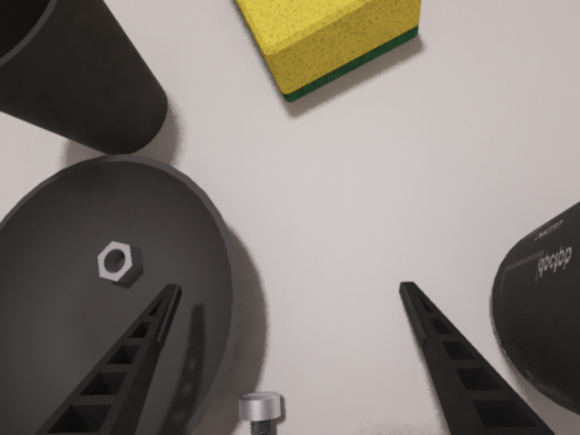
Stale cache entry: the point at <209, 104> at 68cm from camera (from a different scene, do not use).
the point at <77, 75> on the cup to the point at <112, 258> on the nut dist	8cm
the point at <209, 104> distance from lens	19cm
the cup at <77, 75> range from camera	14cm
